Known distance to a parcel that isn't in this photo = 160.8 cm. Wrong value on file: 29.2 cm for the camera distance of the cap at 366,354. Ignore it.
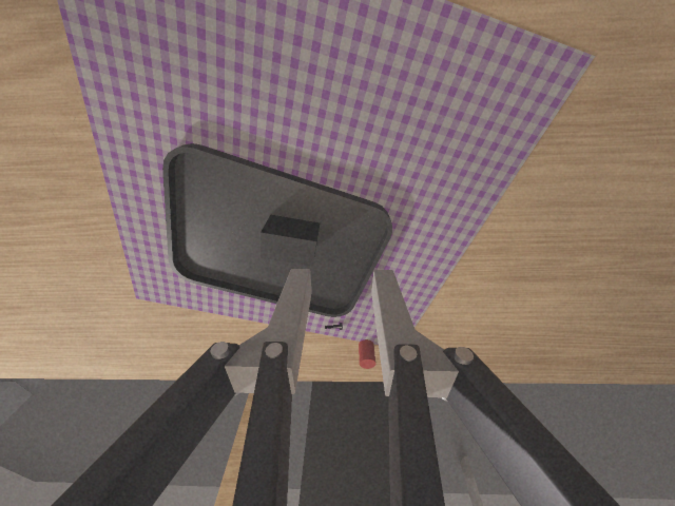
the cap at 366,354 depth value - 34.8 cm
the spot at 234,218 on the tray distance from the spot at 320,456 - 127.1 cm
